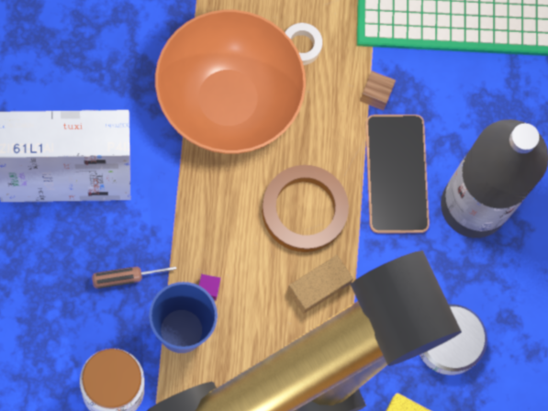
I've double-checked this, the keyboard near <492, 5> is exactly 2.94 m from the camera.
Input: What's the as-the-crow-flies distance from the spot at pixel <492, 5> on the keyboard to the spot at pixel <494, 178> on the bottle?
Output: 0.48 m
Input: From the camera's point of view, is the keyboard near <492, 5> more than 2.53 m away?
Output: yes
